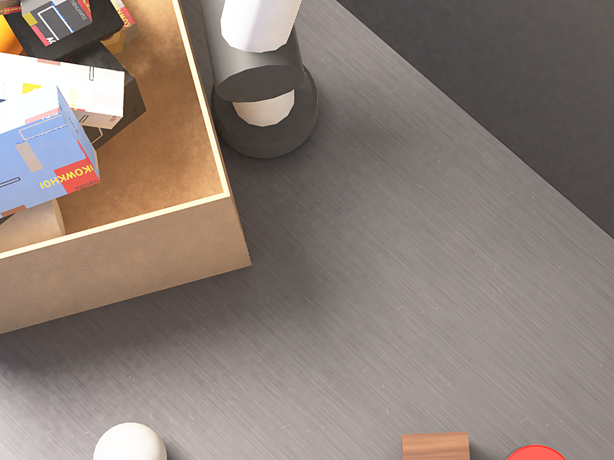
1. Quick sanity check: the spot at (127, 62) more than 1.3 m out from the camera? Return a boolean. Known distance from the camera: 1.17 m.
false
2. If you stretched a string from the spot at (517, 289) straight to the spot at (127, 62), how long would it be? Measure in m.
~0.34 m
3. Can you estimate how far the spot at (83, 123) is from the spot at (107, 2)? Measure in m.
~0.09 m
